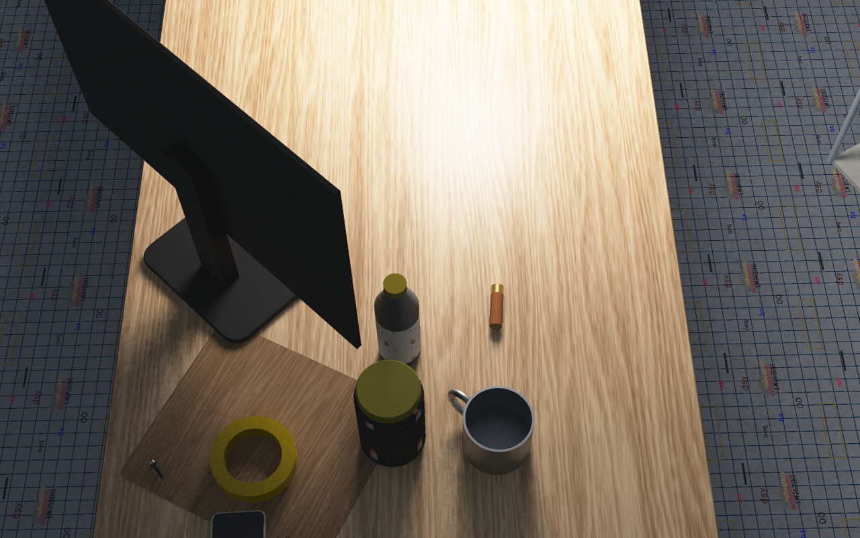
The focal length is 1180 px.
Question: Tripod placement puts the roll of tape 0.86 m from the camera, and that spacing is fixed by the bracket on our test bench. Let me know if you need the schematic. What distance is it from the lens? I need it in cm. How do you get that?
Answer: Distance from the camera = 86.0 cm, as given
There's nothing to calculate: the depth is 86.0 cm.
